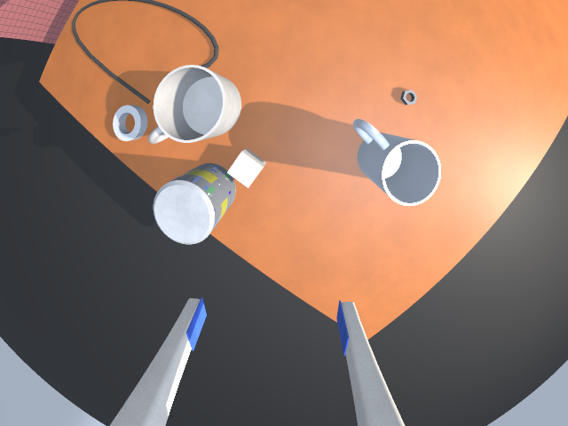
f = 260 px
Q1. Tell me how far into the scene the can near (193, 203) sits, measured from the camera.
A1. 10.2 inches or so.

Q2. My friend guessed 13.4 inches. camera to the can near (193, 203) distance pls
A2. The depth is 10.2 inches.

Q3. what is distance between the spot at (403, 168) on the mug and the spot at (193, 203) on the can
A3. That's roughly 10.5 inches.

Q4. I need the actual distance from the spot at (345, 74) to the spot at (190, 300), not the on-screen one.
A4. About 12.5 inches.

